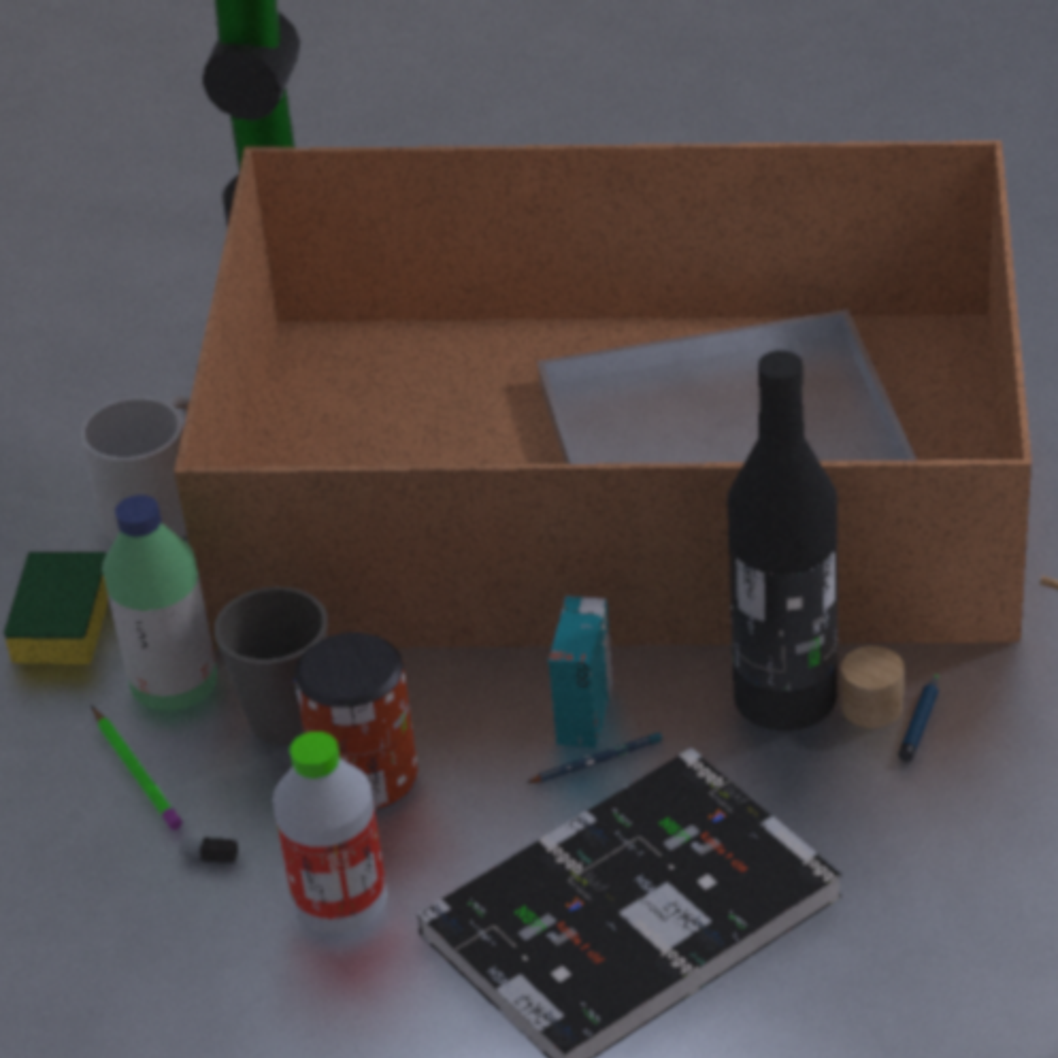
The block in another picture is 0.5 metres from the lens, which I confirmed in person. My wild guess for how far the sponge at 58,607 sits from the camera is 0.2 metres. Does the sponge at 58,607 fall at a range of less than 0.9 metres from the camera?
No.
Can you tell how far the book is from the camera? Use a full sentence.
Seen from the camera, the book lies at a depth of 2 metres.
